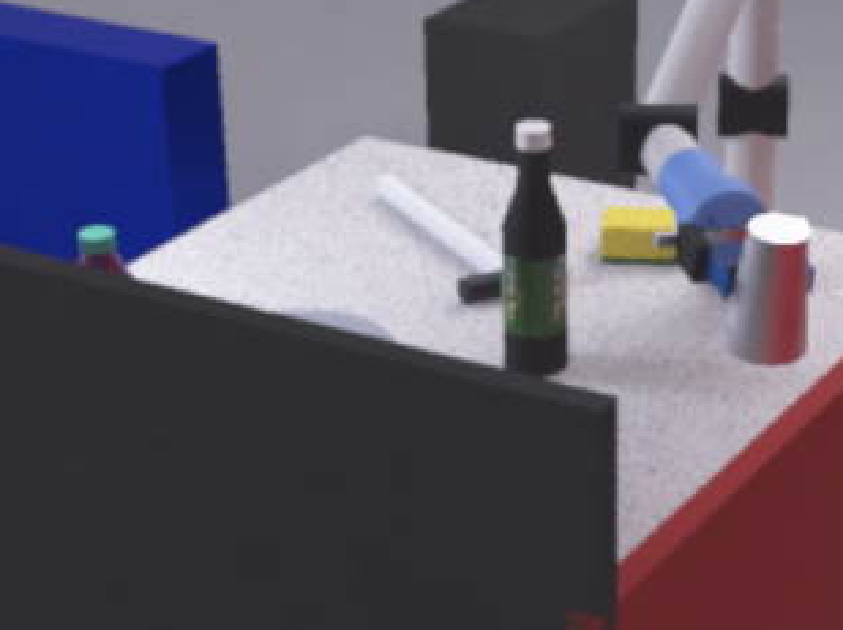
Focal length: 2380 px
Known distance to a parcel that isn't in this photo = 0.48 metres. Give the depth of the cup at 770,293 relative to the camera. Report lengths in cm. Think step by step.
Real size ≈ 5.4 cm
Endpoints: (733, 289), (804, 291)
Apparent size = √((804 - 733)² + (291 - 289)²) = 71 px
Depth = focal length × real size / apparent size = 2380 × 5.4 / 71 = 181.0 cm
